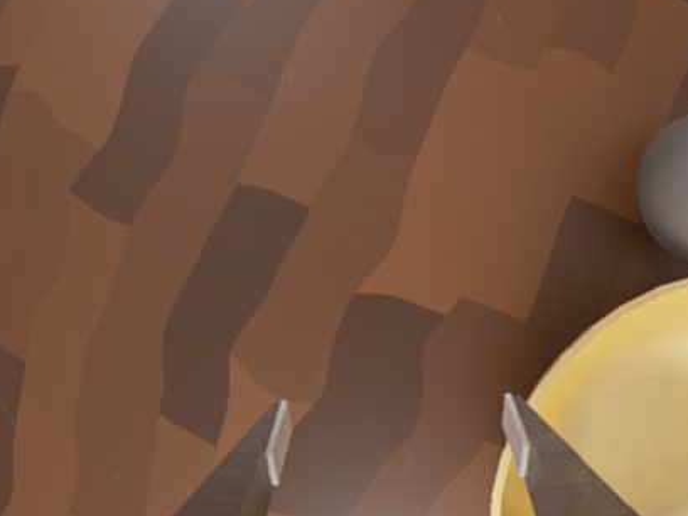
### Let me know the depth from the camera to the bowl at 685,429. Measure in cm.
roughly 19 centimetres

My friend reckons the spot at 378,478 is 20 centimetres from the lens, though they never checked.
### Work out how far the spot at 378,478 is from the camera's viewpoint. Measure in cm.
roughly 21 centimetres

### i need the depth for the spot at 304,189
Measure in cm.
roughly 20 centimetres

